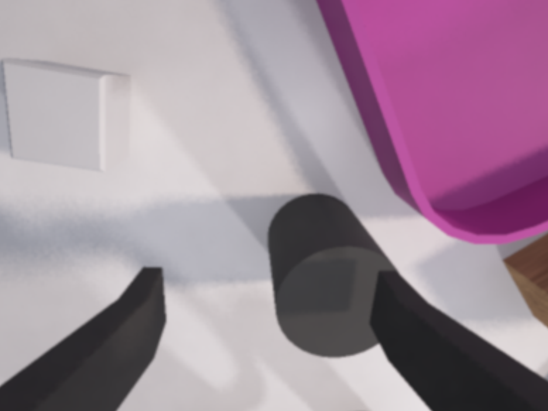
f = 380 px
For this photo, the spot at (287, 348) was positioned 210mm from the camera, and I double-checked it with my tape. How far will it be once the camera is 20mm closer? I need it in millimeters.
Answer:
190
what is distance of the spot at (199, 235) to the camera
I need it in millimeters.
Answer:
185
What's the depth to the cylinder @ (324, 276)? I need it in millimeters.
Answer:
127
